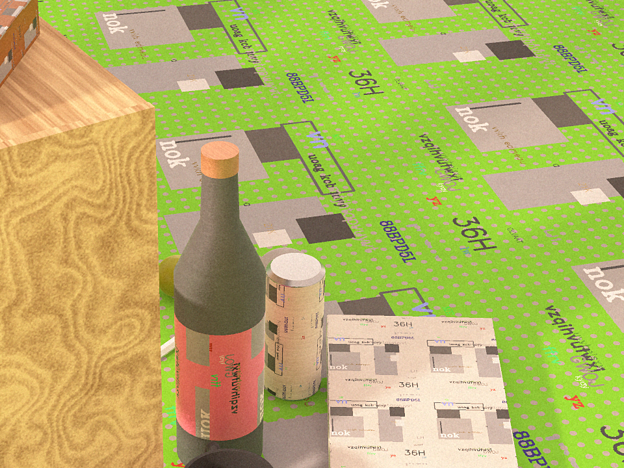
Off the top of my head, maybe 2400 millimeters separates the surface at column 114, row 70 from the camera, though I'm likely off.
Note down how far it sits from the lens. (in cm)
approximately 202.1 centimeters
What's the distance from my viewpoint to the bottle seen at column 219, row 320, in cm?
approximately 127.4 centimeters
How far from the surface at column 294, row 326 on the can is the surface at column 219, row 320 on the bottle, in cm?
approximately 14.3 centimeters
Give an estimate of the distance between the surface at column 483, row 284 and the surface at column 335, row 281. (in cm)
approximately 15.3 centimeters
